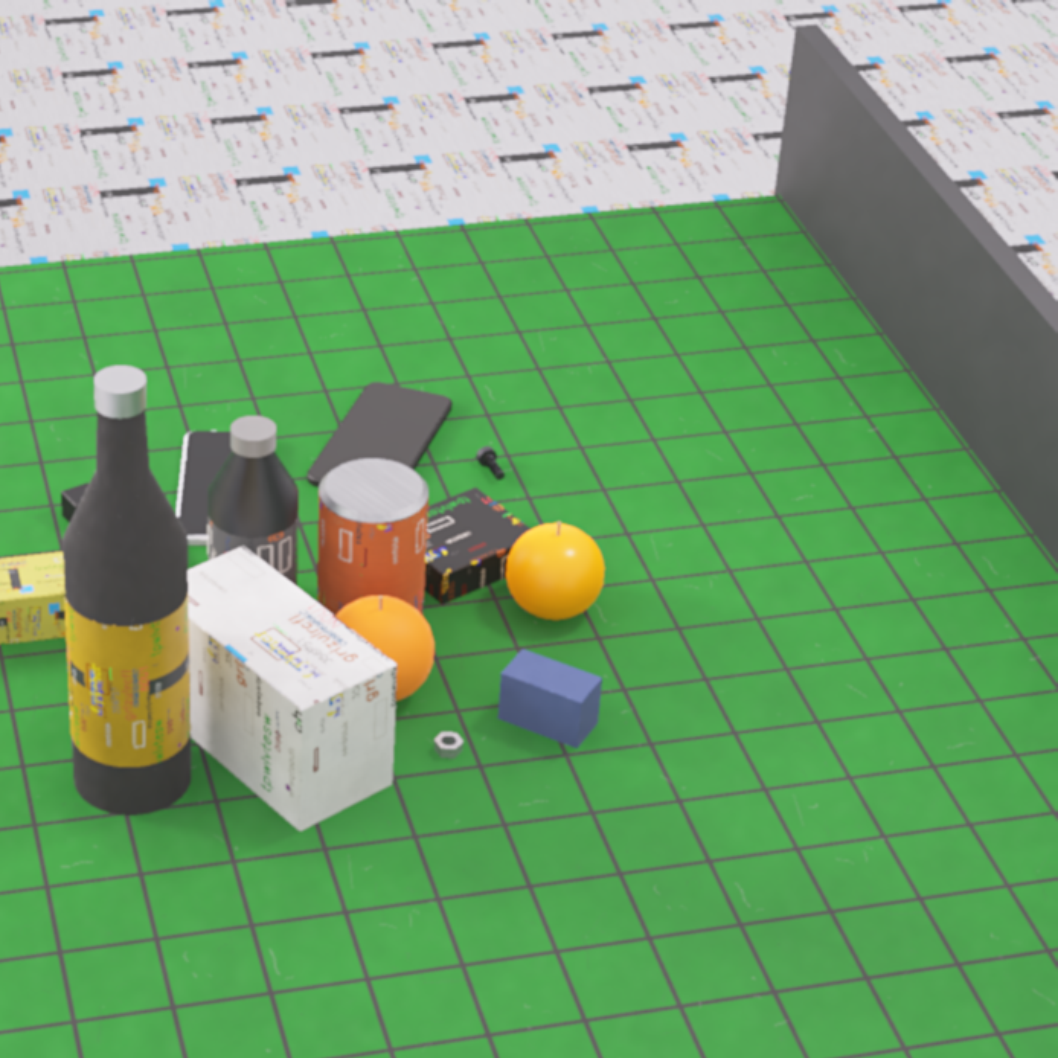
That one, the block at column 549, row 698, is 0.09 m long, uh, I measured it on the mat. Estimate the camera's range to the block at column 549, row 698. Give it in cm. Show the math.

Real size = 9.0 cm (from the question)
Opposite edges: (501, 680), (598, 716)
Apparent size = √((598 - 501)² + (716 - 680)²) = 103 px
Focal length ≈ 2680 px
Depth = focal length × real size / apparent size = 2680 × 9.0 / 103 = 234.2 cm
